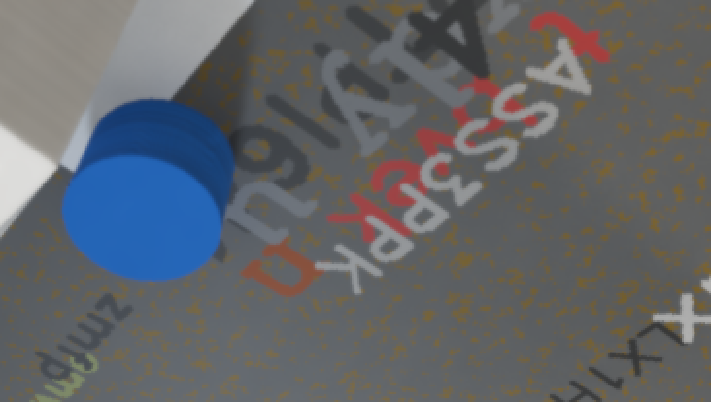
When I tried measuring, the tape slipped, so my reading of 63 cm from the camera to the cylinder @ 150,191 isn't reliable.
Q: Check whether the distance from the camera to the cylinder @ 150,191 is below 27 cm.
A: Yes.
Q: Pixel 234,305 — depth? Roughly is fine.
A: The depth is 23 cm.
